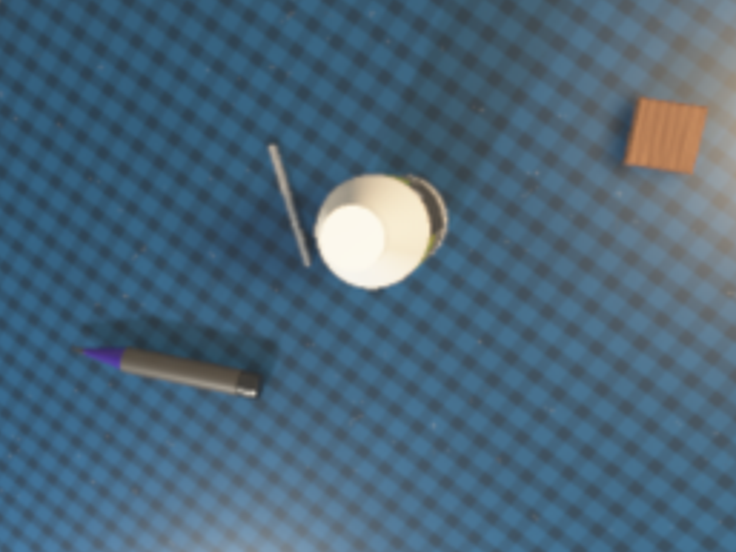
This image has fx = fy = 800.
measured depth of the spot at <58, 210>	551 millimetres
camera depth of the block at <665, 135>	449 millimetres
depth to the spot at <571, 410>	497 millimetres
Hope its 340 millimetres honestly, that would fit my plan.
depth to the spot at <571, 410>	497 millimetres
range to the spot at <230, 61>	513 millimetres
